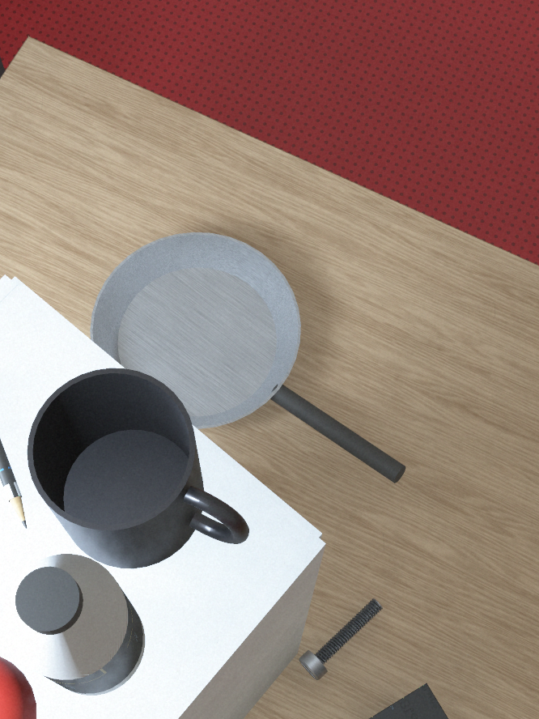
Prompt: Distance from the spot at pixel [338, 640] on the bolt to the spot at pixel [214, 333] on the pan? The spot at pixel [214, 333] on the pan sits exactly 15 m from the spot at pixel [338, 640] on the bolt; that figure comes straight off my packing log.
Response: Roughly 15 in. The 15 m figure must have the wrong number or unit.

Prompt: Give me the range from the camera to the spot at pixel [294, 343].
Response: 55.1 in

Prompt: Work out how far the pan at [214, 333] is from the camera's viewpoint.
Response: 56.7 in

